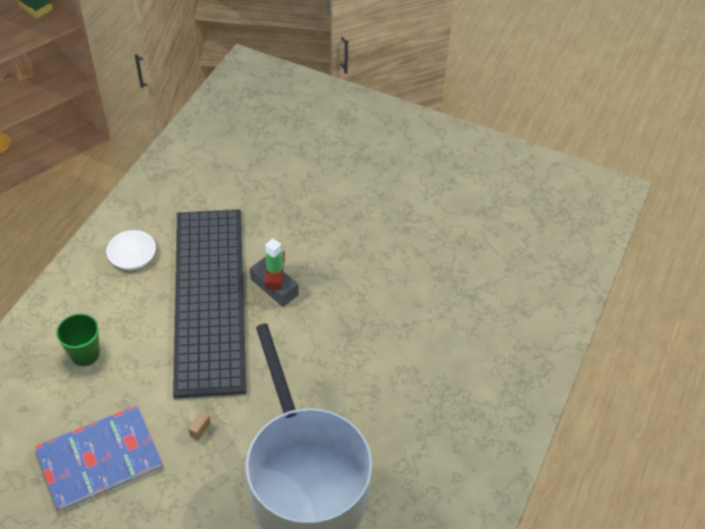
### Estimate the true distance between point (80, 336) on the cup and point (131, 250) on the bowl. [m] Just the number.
0.23

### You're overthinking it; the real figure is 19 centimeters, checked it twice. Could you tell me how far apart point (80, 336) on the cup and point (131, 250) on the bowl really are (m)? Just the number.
0.19

